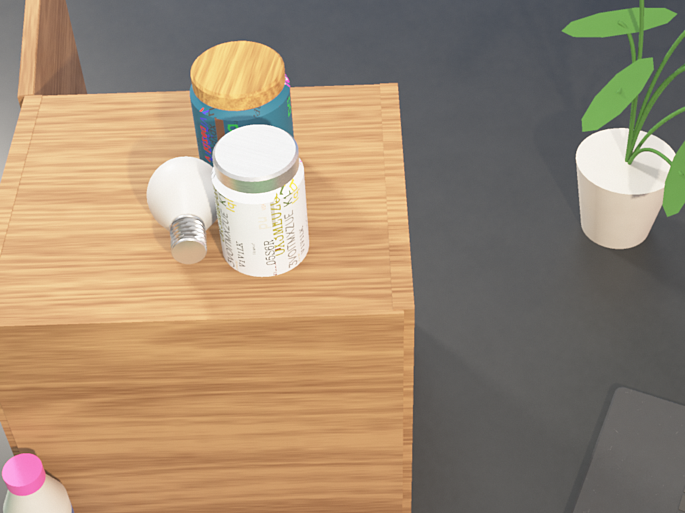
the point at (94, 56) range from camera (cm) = 153.4
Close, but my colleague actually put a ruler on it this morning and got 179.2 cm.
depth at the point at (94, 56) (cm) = 179.2
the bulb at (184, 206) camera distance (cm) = 98.5
